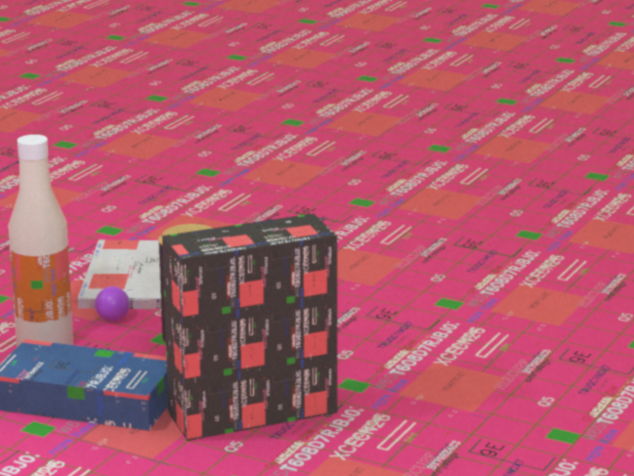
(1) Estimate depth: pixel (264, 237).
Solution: 1.8 m from the camera.
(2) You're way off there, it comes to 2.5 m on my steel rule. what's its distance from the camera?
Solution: The stated value is 2.5 m.
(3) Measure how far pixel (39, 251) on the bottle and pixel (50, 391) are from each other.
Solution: Straight line: 0.2 m.
